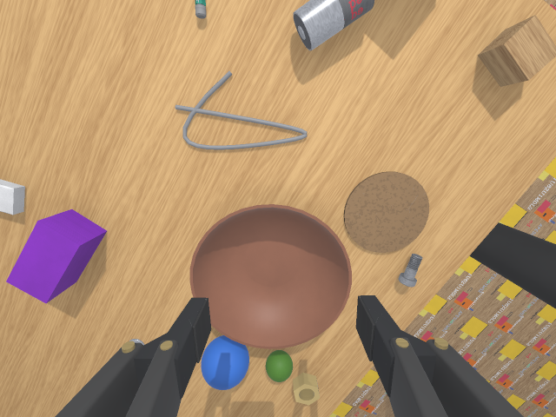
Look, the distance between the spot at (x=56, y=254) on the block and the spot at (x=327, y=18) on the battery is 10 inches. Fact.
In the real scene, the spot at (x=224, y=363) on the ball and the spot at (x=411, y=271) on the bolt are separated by 7 inches, point to point.
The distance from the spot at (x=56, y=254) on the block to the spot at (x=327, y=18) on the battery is 10 inches.
